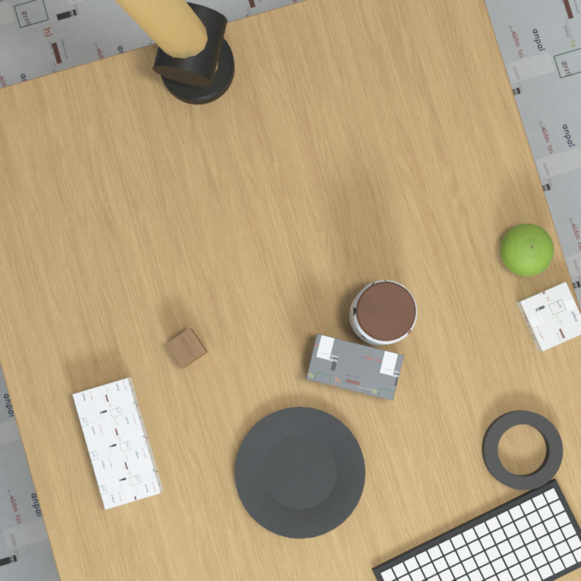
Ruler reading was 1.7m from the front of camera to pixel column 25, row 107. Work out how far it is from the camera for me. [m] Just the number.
1.7
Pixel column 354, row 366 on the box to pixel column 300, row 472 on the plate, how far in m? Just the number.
0.18
